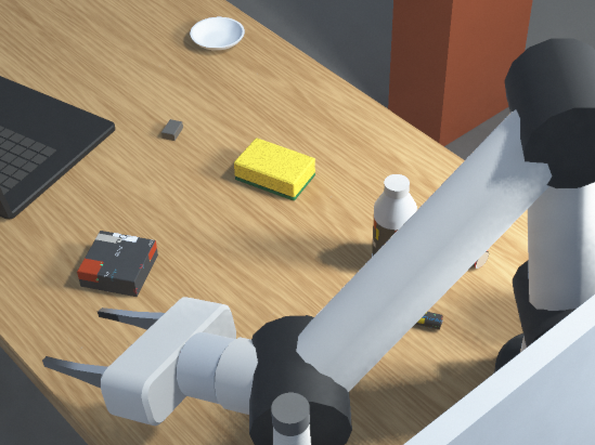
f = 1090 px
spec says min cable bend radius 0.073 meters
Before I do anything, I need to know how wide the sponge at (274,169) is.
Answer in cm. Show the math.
Distance: about 147.3 cm
Edge pixels: (266, 191), (282, 147)
Size in pixels = sqrt((282 - 266)^2 + (191 - 147)^2) = 47 px
True size = distance * size in pixels / focal length = 147.3 * 47 / 1090 = 6.4 cm
